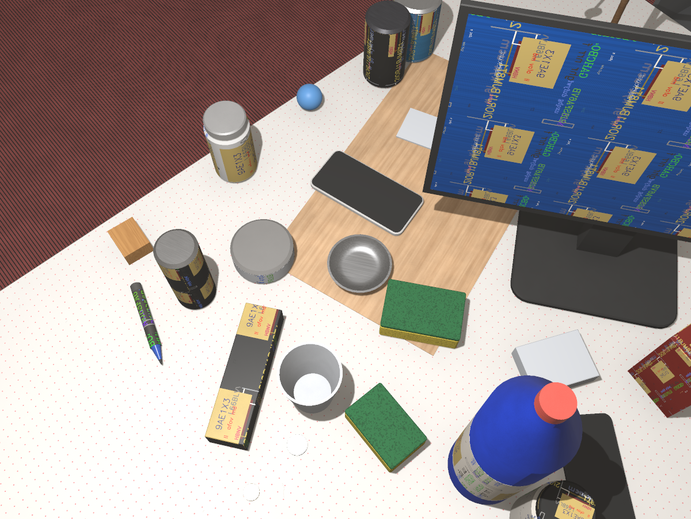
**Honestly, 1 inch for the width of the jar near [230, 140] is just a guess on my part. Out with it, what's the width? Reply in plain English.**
For the jar near [230, 140], the width is 2.4 inches.

